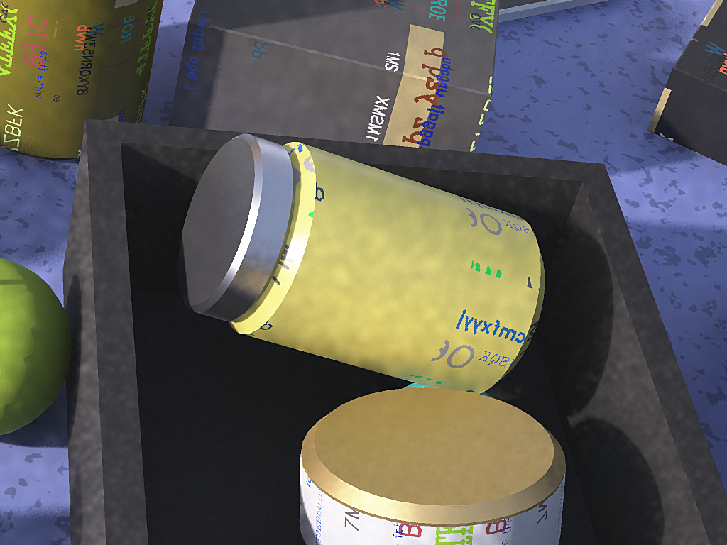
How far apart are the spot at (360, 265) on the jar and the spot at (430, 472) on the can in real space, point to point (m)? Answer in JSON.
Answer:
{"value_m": 0.075}
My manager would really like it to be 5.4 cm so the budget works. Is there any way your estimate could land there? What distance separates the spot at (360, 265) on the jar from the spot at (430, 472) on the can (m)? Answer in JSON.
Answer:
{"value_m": 0.075}
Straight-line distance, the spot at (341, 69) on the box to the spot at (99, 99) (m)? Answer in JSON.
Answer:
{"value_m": 0.099}
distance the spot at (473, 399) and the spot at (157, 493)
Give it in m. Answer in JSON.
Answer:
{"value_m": 0.114}
